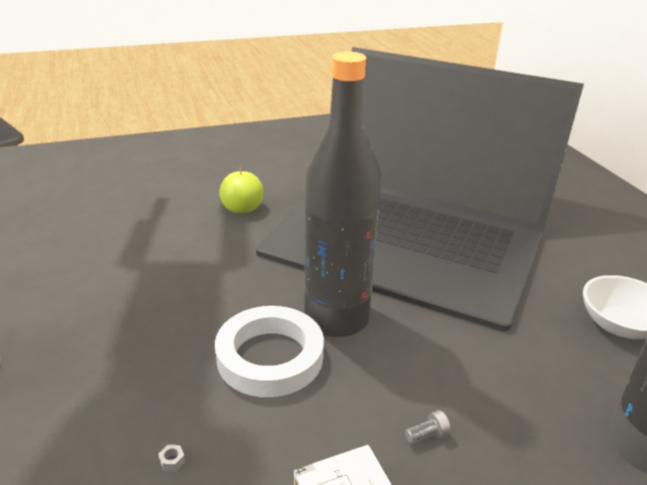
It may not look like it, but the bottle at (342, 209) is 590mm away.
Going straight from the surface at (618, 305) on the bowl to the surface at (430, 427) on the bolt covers 322mm.
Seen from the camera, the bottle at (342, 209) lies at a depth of 590mm.
